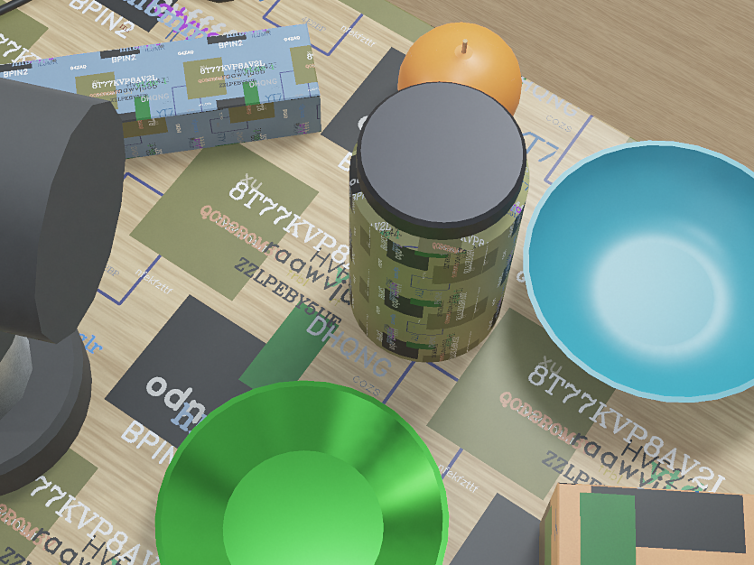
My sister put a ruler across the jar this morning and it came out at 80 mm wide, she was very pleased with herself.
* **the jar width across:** 80 mm
